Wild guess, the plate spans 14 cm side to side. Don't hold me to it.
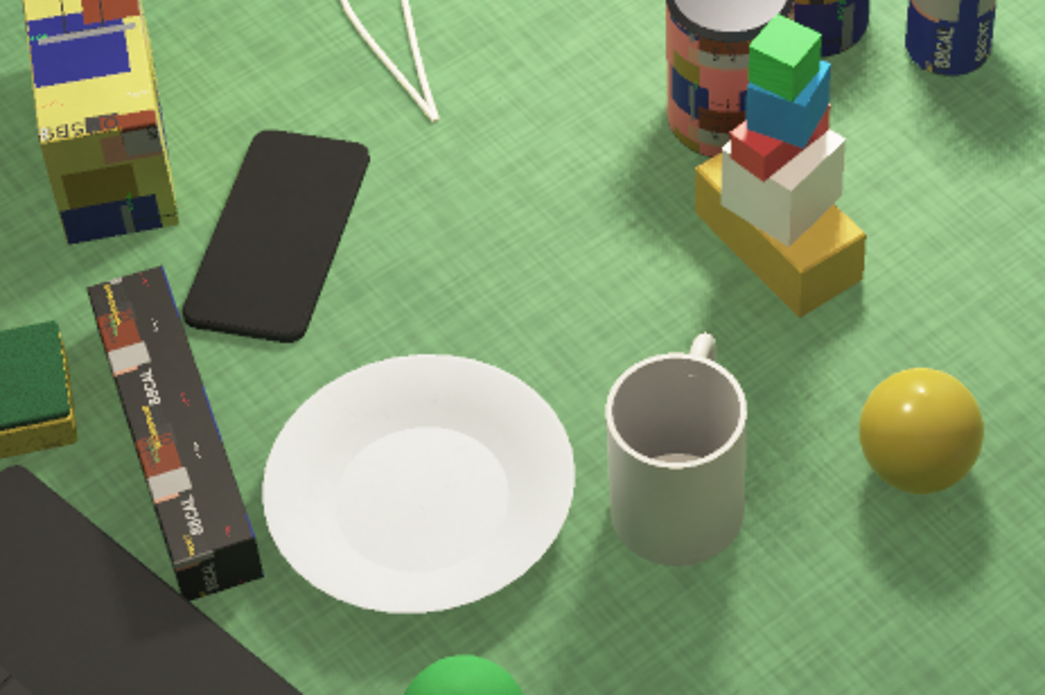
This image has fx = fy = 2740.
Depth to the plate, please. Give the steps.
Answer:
Physical span ≈ 16.2 cm
Edges: (266, 502), (572, 464)
Span in the image = √((572 - 266)² + (502 - 464)²) = 308 px
Distance = focal length × physical span / span in the image = 2740 × 16.2 / 308 = 144.1 cm
